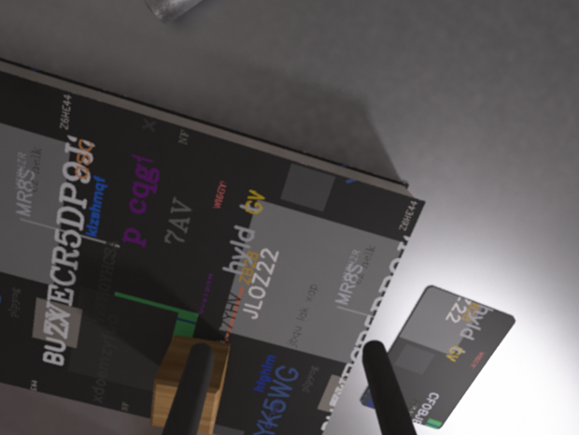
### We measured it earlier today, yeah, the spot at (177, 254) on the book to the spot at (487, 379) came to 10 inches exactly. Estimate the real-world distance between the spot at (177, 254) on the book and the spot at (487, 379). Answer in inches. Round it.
10 inches.

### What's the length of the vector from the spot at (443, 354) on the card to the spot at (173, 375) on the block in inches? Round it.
Roughly 8 inches.

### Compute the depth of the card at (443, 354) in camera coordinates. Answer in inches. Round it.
Roughly 12 inches.

